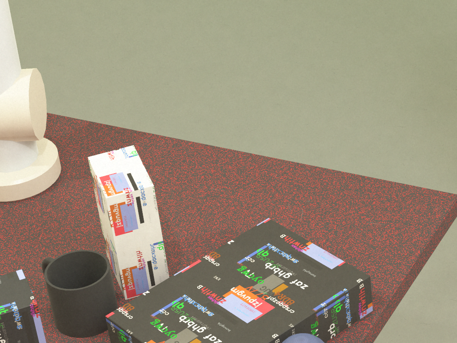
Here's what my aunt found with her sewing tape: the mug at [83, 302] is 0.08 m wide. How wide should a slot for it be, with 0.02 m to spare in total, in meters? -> 0.1 m.
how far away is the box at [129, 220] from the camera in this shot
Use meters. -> 1.85 m.
